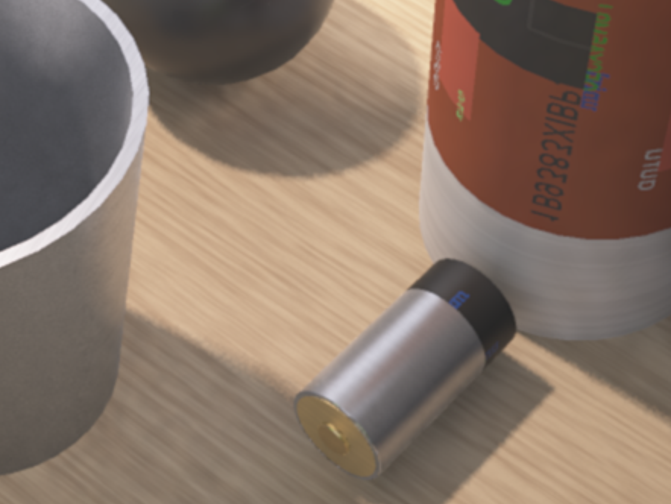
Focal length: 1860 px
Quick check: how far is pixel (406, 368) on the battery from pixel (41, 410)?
Around 80 millimetres.
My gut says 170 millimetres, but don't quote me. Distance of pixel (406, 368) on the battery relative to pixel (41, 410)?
Around 80 millimetres.
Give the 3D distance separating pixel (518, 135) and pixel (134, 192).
Around 84 millimetres.
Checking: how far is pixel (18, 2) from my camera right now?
Around 397 millimetres.
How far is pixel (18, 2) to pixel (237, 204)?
Around 96 millimetres.
